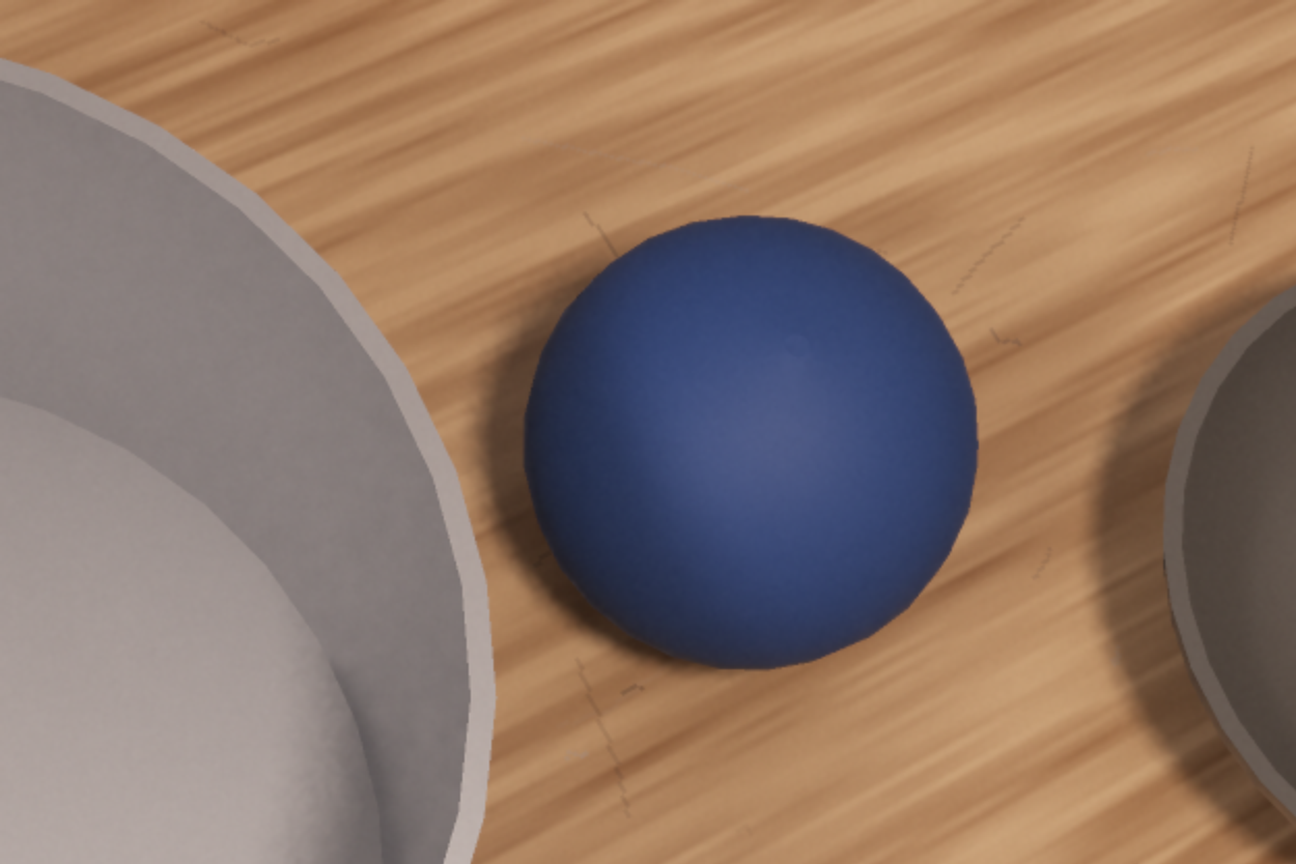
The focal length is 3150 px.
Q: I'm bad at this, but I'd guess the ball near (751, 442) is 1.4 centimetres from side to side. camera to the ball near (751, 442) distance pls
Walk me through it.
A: Physical span ≈ 6.5 cm
Opposite edges: (547, 340), (953, 543)
Apparent span = √((953 - 547)² + (543 - 340)²) = 454 px
Distance = focal length × physical span / apparent span = 3150 × 6.5 / 454 = 45.1 cm
